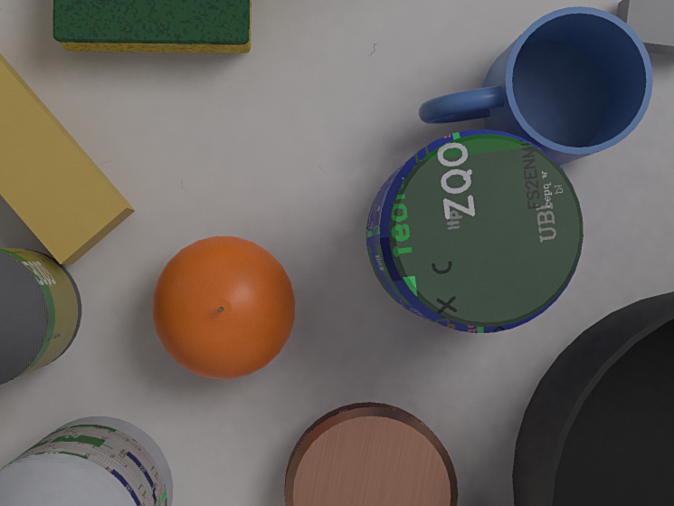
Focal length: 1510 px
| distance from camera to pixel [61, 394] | 766 mm |
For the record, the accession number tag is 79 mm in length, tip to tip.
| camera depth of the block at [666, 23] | 749 mm |
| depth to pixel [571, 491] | 770 mm |
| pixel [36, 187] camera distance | 724 mm |
